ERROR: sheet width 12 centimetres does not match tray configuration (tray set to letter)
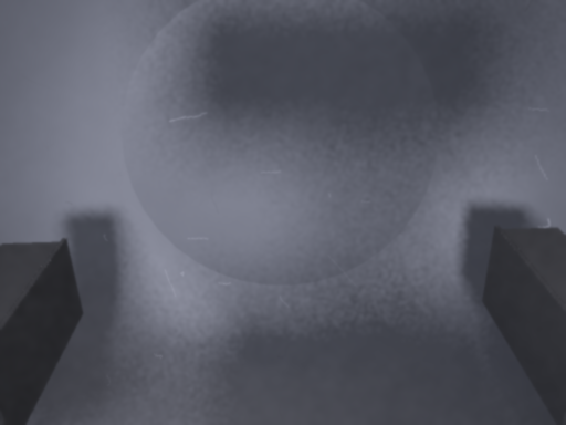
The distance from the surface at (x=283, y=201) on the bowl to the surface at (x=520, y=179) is 5.5 centimetres.
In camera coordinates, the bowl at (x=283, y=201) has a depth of 13.1 centimetres.
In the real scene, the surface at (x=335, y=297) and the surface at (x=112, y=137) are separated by 6.8 centimetres, point to point.
